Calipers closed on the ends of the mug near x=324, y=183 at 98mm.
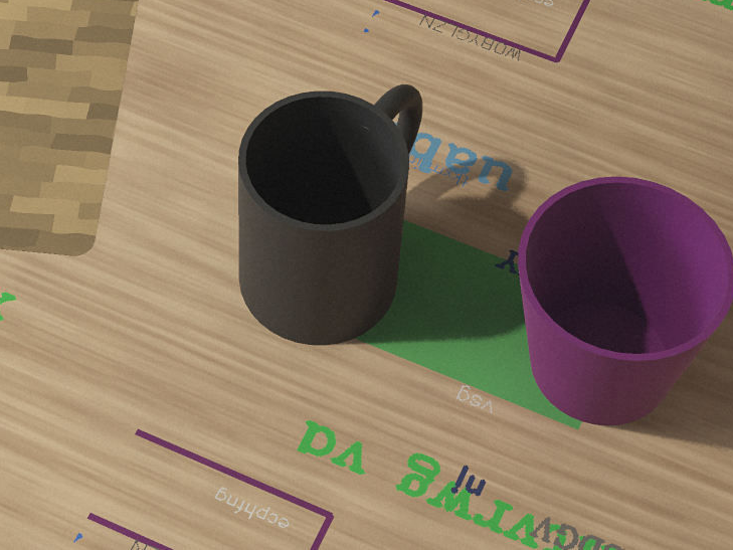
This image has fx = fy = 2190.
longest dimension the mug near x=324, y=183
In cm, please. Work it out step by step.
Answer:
Physical size = 9.8 cm (as stated)
No estimate is needed, so the answer is 9.8 cm.
